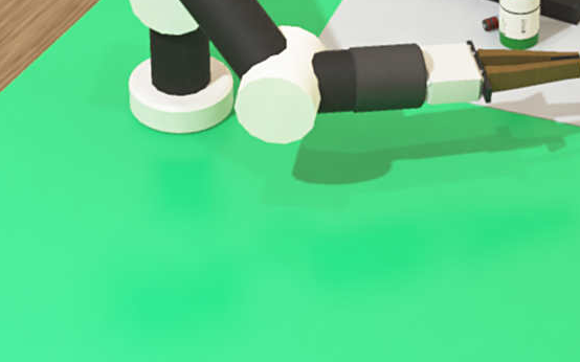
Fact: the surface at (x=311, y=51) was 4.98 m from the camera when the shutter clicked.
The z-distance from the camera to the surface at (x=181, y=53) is 5.11 m.
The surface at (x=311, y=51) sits 4.98 m from the camera.
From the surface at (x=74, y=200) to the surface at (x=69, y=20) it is 1.98 m.
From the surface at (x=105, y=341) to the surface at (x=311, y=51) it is 0.45 m.
